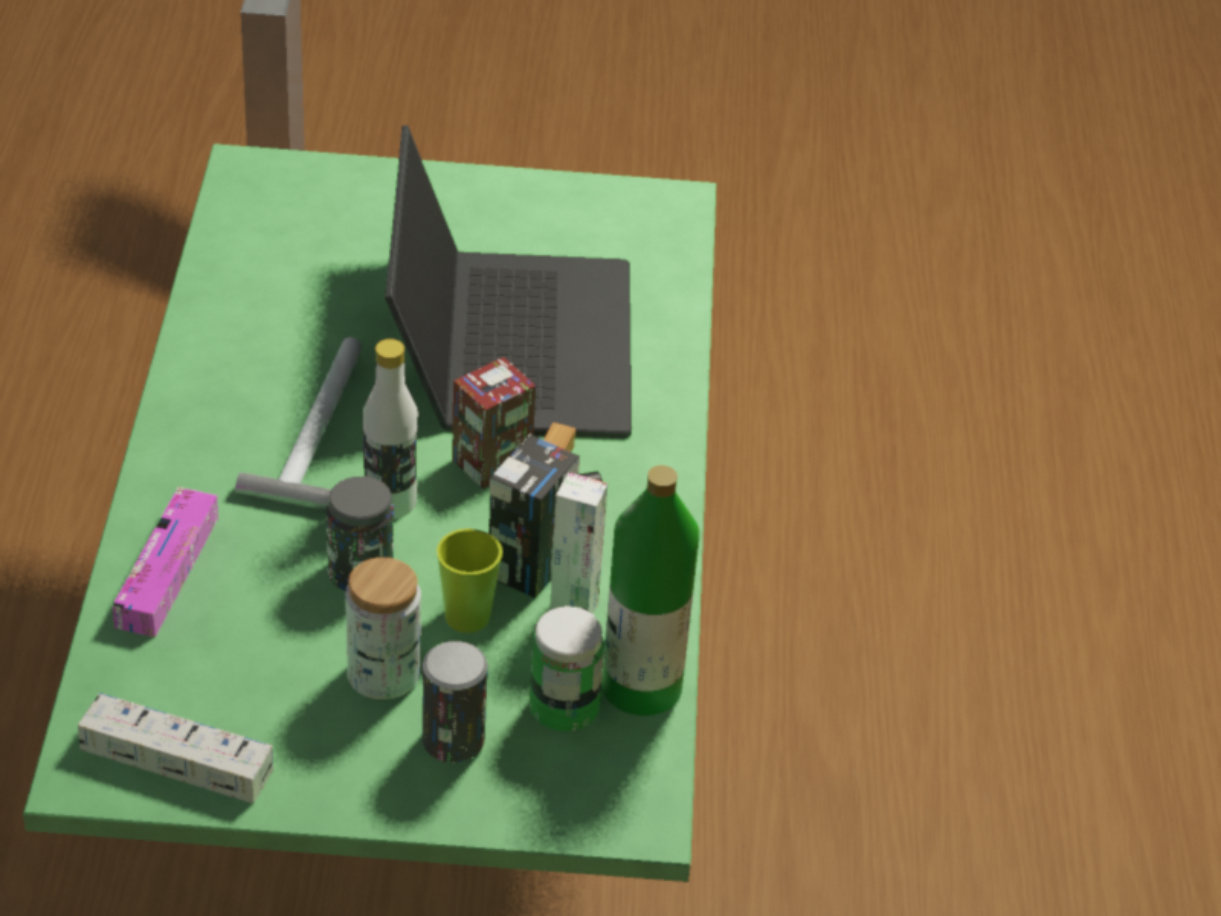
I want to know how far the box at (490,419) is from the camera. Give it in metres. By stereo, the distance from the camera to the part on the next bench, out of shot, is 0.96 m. Somewhere near 2.91 m.
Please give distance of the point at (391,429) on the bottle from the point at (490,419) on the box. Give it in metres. Straight line: 0.13 m.
